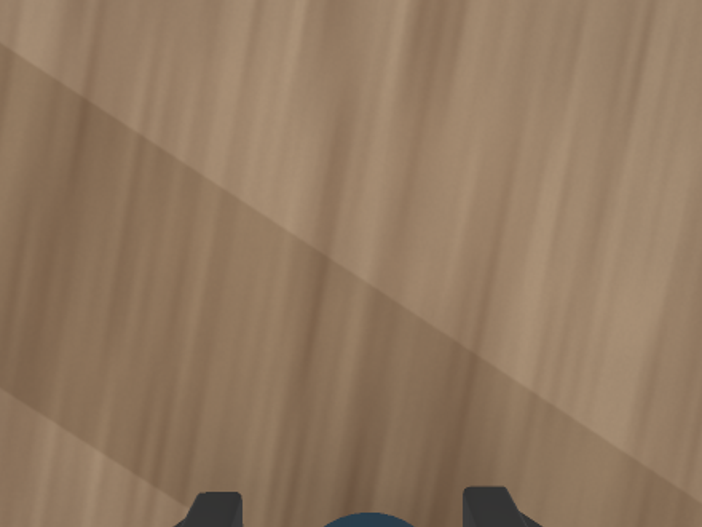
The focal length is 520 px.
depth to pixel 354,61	102 mm
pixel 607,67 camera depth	103 mm
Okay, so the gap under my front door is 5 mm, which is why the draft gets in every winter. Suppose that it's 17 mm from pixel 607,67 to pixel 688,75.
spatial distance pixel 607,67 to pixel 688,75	17 mm
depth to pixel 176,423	108 mm
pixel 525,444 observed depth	109 mm
